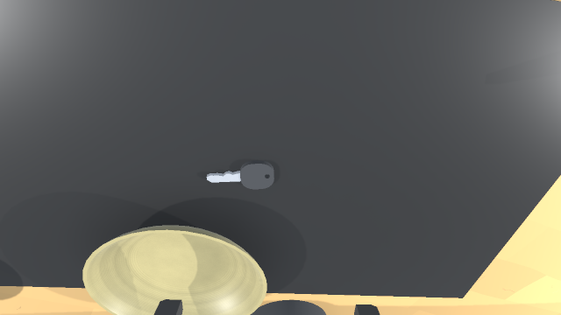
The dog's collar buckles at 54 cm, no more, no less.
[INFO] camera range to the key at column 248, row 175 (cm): 25.6
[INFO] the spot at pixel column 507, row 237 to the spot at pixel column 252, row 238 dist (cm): 23.2
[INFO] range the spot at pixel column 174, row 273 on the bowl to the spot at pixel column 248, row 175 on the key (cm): 13.9
